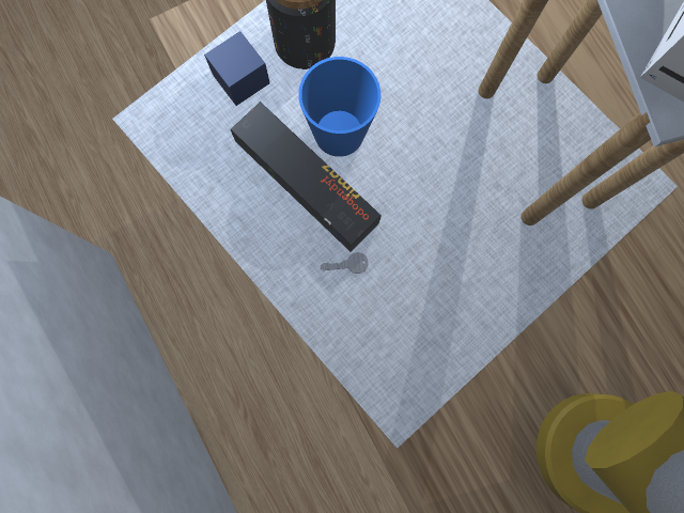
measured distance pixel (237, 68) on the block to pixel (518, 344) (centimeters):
42
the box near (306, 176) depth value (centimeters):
64
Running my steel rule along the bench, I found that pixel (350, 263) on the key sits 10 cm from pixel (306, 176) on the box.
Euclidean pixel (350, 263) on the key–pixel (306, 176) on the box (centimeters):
10
